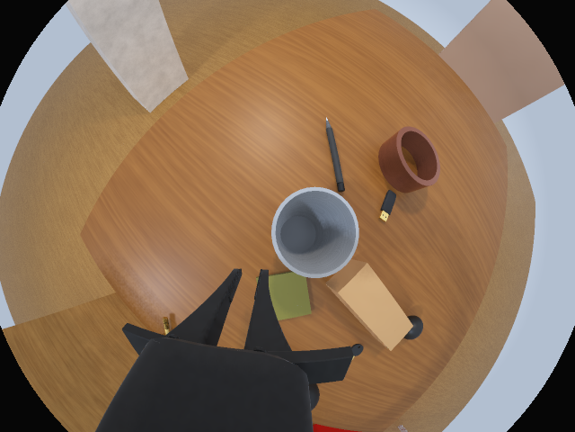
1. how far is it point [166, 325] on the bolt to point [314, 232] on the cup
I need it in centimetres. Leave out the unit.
23.1
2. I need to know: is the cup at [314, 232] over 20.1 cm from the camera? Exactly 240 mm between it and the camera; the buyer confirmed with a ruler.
yes
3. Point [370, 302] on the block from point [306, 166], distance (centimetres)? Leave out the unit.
19.2
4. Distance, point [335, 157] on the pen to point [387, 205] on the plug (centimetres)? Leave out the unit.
10.3
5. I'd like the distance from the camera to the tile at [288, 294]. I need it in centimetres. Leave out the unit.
22.4
